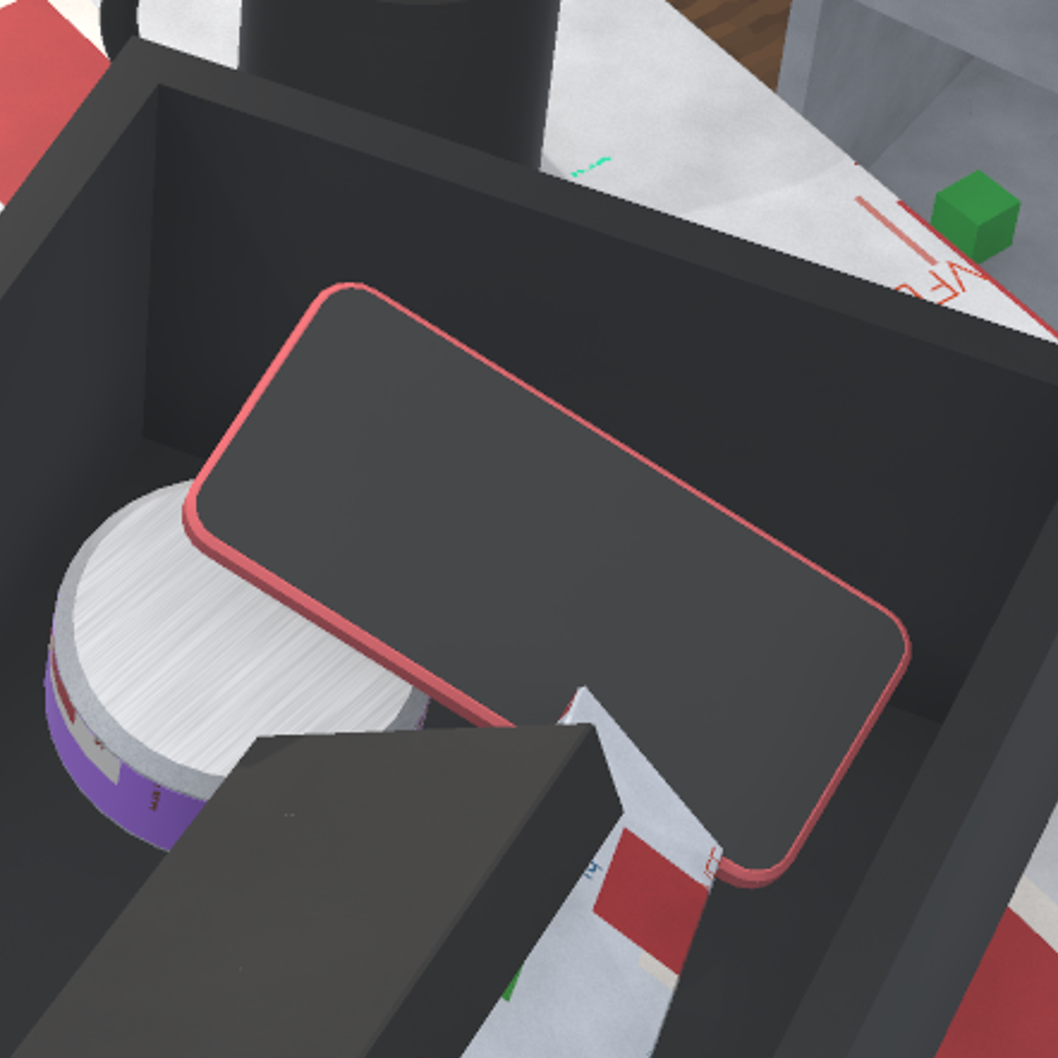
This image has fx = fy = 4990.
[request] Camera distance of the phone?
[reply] 1.087 m
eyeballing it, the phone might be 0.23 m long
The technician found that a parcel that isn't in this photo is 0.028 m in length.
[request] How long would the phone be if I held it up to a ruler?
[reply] 0.152 m
